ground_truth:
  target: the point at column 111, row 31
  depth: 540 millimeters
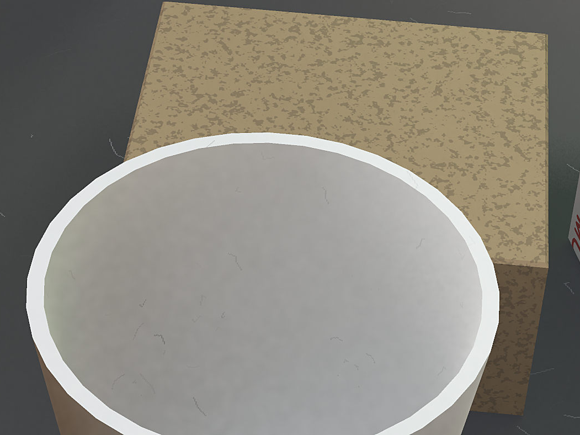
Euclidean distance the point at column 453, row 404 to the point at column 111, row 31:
250 millimeters
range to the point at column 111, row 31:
540 millimeters
